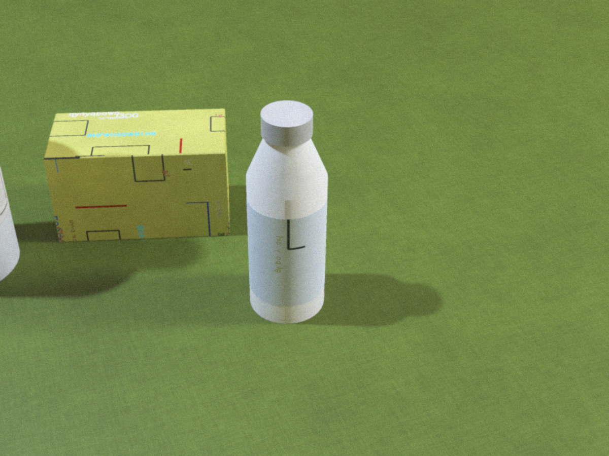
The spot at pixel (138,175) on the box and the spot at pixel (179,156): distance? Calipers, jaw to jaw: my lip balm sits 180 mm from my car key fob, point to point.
about 32 mm

